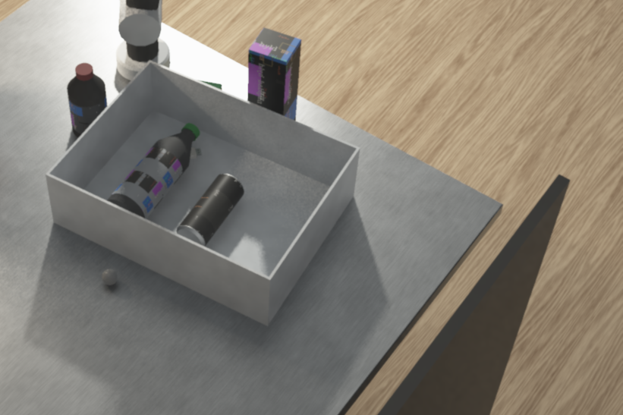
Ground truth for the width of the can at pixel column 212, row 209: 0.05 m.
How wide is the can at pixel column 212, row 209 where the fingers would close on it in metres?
0.05 m
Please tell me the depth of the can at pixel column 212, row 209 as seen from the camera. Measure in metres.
1.78 m
